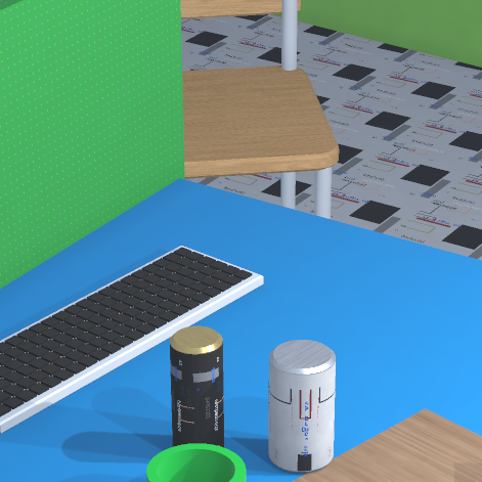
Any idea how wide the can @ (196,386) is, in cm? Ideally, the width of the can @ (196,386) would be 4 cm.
5 cm

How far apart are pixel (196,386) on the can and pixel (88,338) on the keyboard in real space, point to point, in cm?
28 cm

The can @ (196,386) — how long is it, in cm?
12 cm

